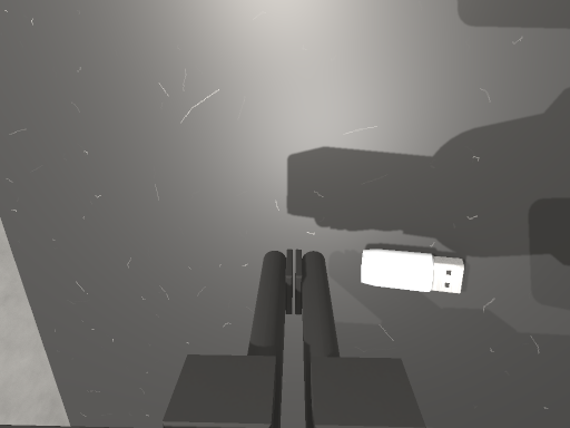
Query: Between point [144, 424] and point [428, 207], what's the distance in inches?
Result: 9.9 inches
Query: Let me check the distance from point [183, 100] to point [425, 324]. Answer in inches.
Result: 6.1 inches
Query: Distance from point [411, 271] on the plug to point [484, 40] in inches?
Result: 3.5 inches
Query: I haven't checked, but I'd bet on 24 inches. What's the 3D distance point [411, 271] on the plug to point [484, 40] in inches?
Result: 3.5 inches
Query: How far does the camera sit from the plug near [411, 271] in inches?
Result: 5.9 inches
